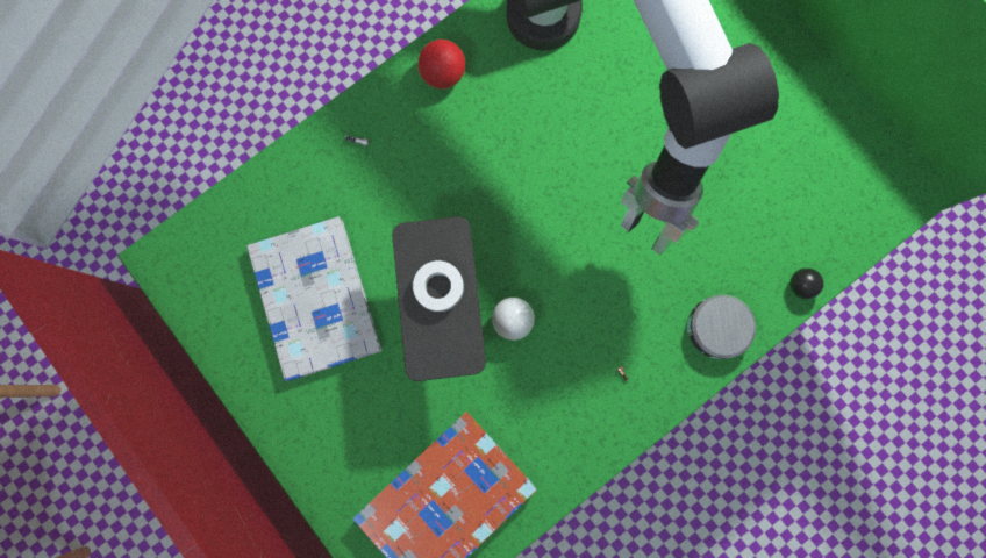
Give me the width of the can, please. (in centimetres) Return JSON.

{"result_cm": 8.9}

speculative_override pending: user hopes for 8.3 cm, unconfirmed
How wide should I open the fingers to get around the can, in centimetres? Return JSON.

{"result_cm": 8.9}

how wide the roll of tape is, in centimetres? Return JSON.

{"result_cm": 6}

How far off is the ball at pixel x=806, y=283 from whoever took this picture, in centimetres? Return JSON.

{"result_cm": 98}

